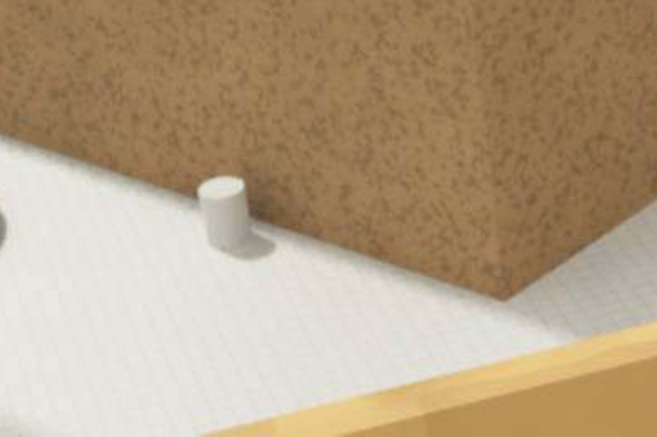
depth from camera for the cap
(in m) 1.22
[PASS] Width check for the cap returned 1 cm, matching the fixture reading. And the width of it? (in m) 0.01
